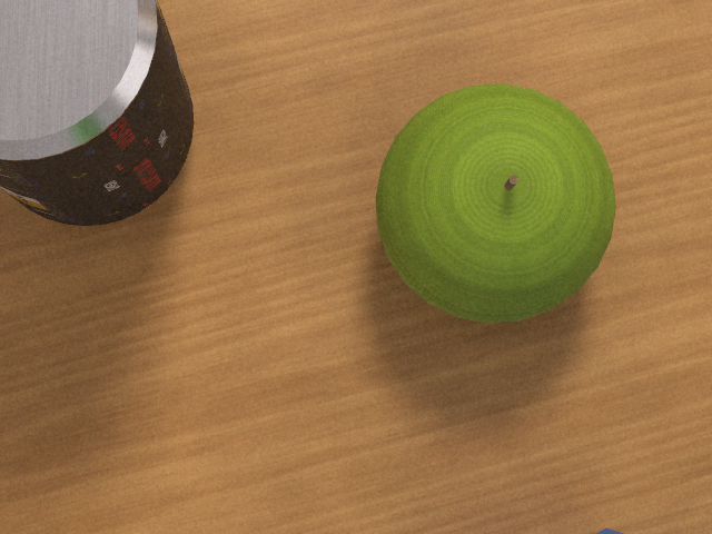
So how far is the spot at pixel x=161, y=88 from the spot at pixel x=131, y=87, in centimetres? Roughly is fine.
3 centimetres.
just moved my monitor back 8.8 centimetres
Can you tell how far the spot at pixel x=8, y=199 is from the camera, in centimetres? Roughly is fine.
48 centimetres.
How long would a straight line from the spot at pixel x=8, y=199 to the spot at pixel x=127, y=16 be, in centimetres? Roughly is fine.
13 centimetres.
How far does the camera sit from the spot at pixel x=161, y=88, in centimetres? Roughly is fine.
39 centimetres.
